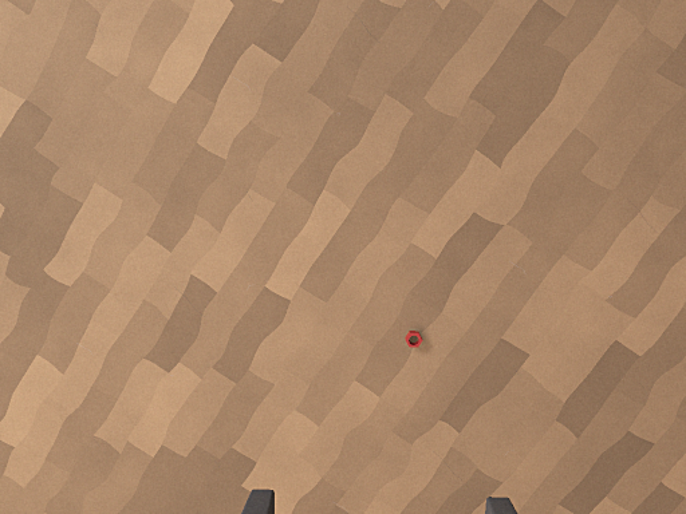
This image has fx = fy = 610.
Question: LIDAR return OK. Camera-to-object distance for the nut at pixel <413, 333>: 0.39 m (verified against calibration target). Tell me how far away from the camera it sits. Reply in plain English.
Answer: 0.39 m from the camera.

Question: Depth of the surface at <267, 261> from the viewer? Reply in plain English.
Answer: 0.391 m.

